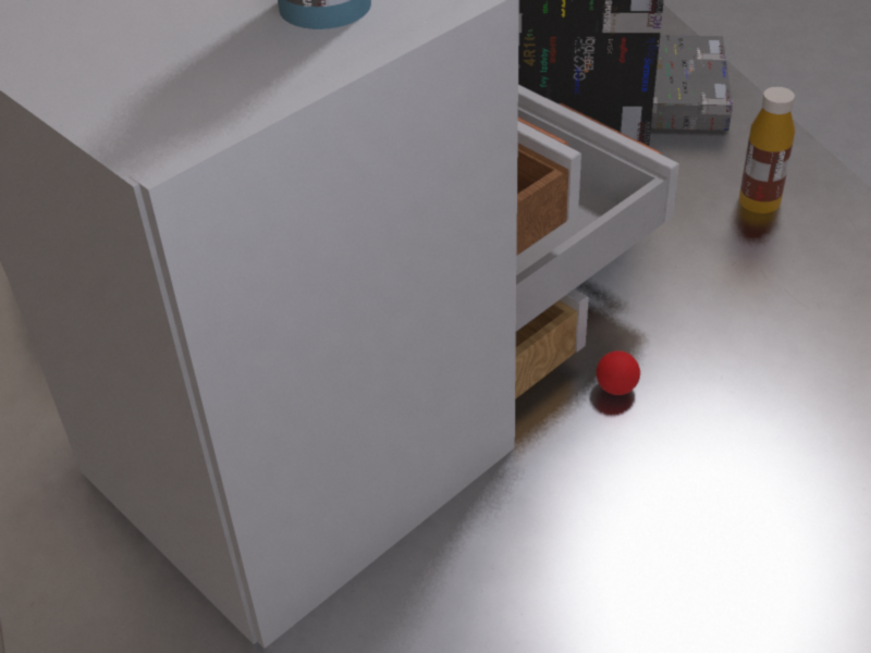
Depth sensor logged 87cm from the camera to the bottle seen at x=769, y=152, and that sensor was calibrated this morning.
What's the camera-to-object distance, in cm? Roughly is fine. 87cm
